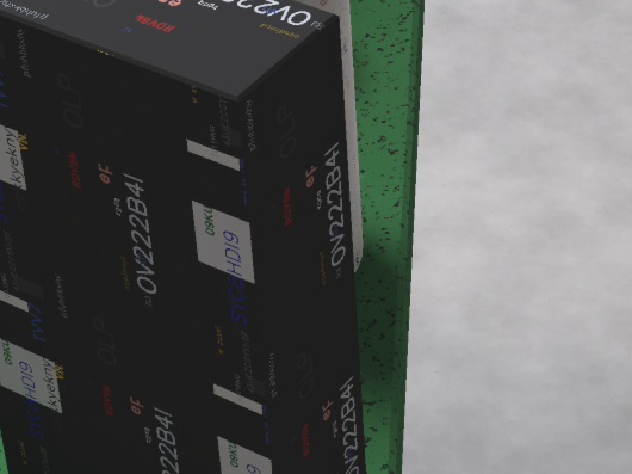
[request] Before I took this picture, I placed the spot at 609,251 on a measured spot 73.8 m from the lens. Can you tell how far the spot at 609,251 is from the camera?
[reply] About 73.8 in, going by the photo. Is 73.8 m a typo?
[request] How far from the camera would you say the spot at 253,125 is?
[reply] about 20.8 in
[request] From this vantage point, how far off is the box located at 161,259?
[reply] about 22.3 in
